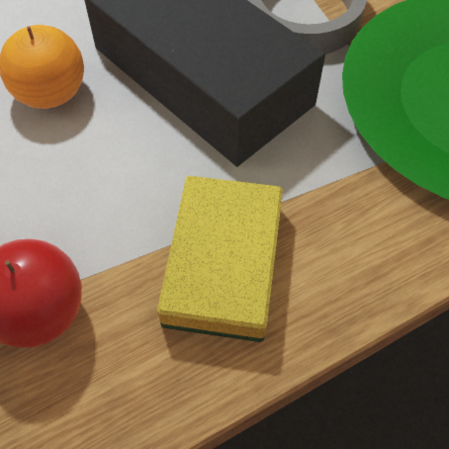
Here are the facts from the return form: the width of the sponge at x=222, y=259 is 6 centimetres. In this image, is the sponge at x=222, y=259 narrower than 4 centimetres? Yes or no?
No
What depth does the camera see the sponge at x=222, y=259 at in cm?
The depth of the sponge at x=222, y=259 is 36 centimetres.
